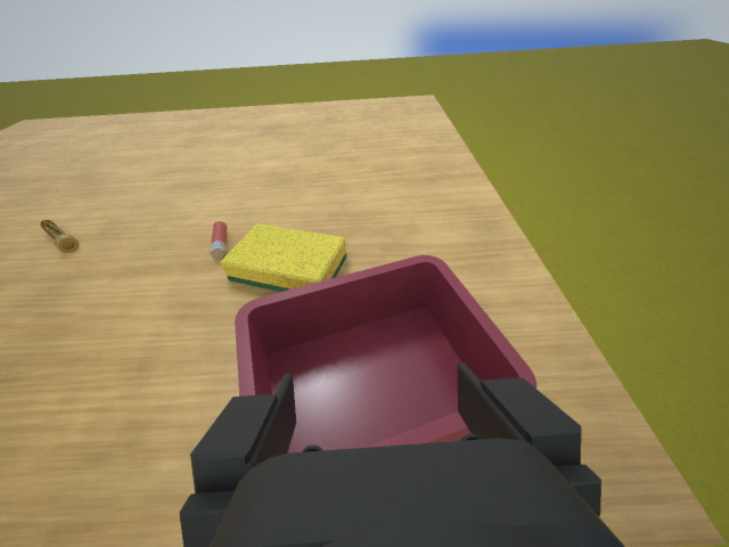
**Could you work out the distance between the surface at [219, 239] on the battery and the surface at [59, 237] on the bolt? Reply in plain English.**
6.7 in or so.

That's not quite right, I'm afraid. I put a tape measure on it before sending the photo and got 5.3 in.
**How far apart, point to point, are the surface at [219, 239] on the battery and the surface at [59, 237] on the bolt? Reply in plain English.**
From what you told me, 5.3 in.

